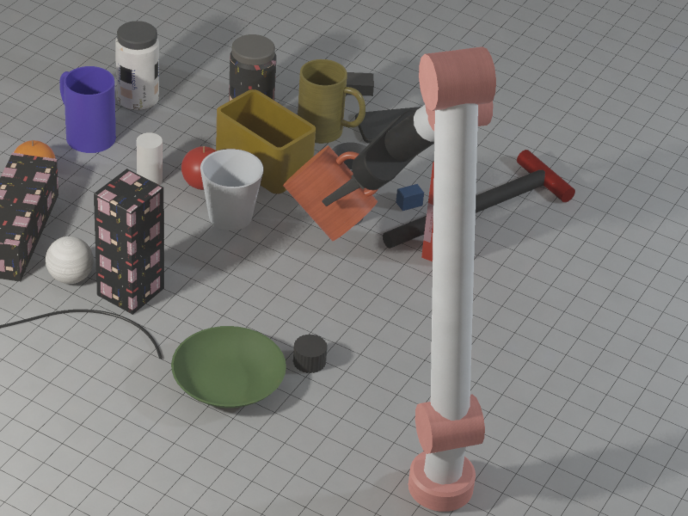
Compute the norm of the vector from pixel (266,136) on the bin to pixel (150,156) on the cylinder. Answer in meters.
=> about 0.22 m
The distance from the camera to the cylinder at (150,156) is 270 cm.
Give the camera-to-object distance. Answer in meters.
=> 2.7 m
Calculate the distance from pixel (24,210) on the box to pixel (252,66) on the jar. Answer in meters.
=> about 0.45 m
